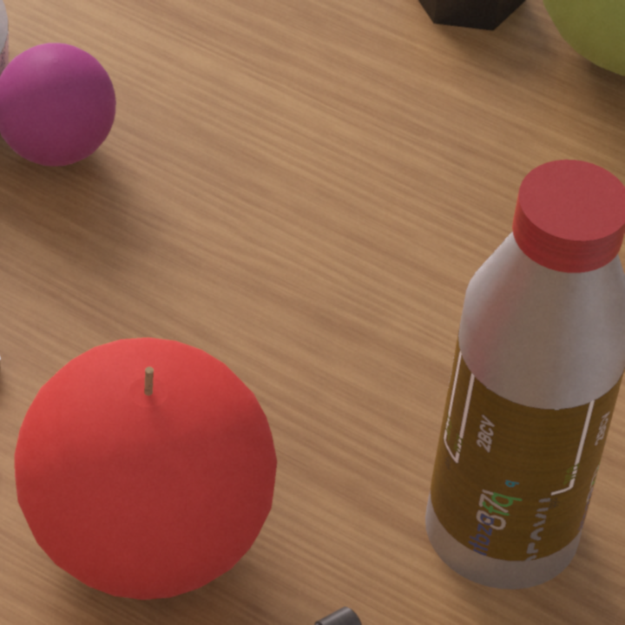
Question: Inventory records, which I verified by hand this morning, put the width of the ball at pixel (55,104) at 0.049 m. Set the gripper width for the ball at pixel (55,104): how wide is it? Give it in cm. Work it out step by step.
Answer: Actual size = 4.9 cm (from the question)
Answer: 4.9 cm
